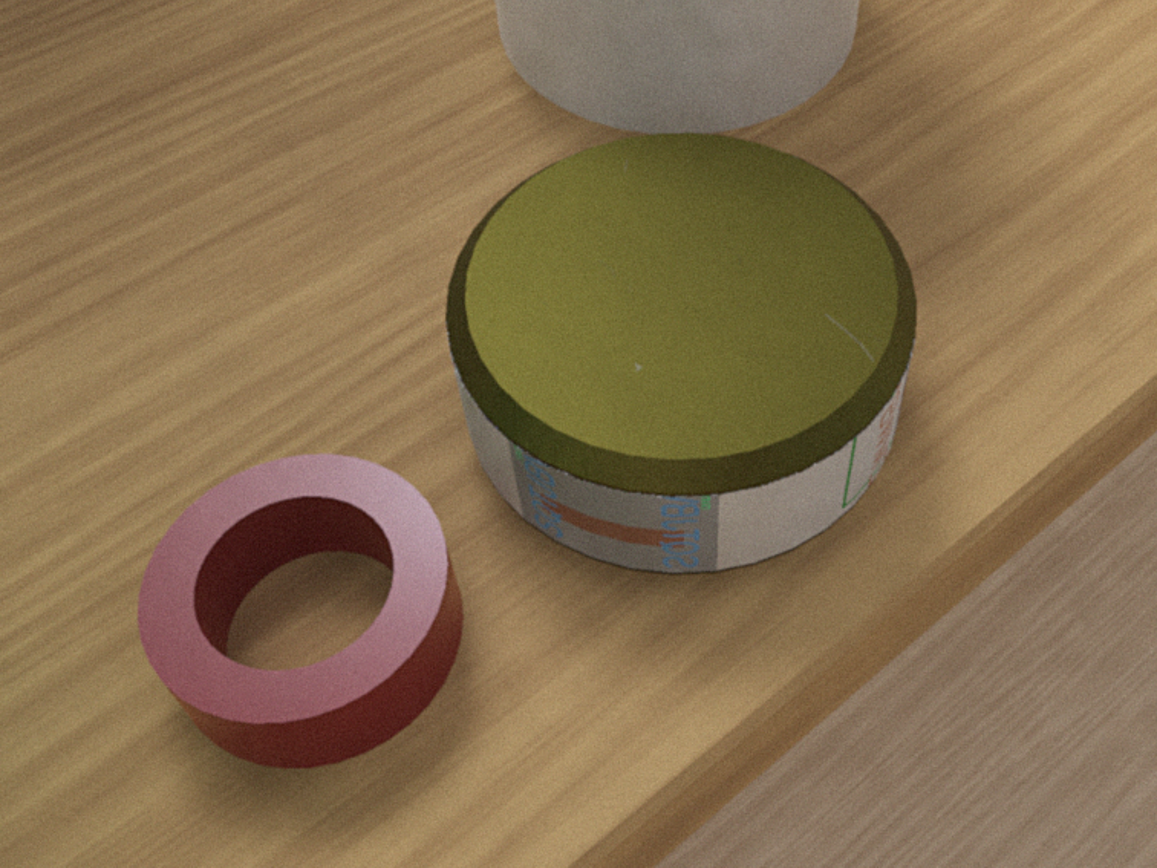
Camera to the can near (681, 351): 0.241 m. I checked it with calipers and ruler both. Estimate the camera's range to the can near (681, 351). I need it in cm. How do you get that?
Depth ≈ 24.1 cm (given)
Answer: 24.1 cm
